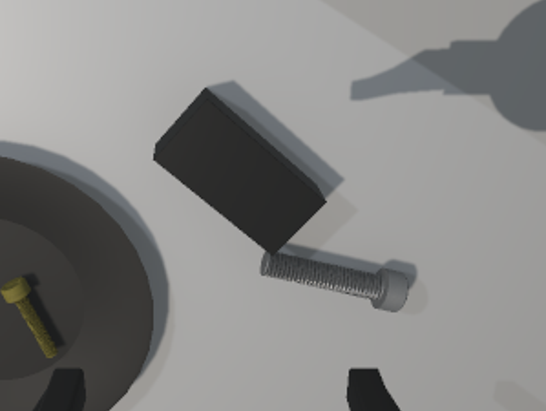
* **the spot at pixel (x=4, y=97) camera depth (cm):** 32.1
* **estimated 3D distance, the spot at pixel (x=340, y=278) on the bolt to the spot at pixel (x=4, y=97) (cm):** 21.4
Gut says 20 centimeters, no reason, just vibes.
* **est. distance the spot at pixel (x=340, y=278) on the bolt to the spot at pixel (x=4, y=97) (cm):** 21.4
